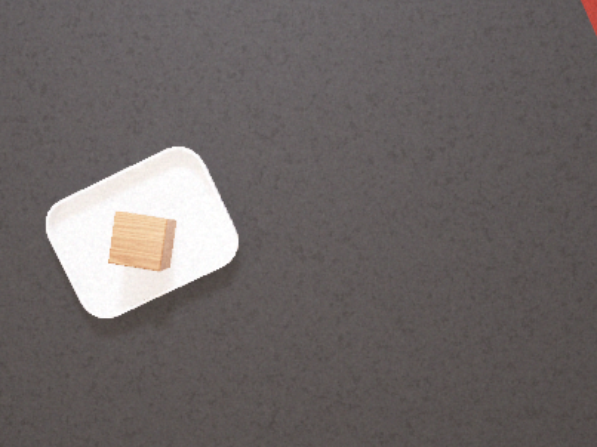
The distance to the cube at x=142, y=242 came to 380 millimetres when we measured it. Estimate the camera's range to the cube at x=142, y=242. 380 millimetres
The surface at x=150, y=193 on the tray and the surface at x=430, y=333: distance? Approx. 273 millimetres
